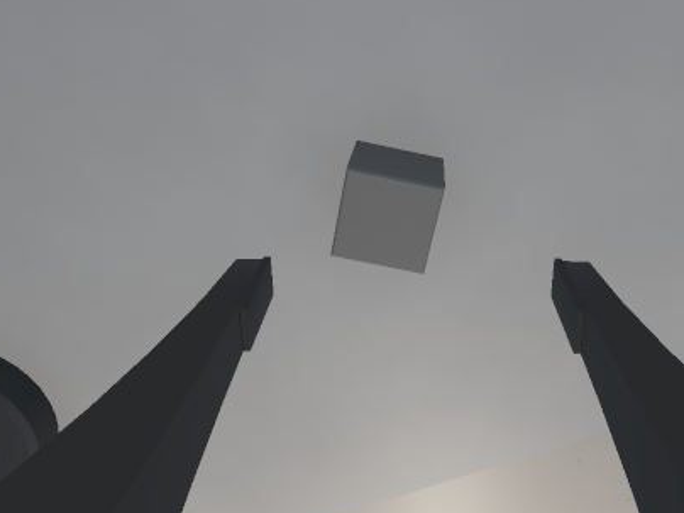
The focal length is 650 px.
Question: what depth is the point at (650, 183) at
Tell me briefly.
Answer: Somewhere near 25.8 cm.

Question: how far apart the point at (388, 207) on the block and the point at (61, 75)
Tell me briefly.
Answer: Looks like 14.4 cm.

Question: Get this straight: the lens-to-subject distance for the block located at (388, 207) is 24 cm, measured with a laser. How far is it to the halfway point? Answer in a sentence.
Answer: That would be 12 cm.

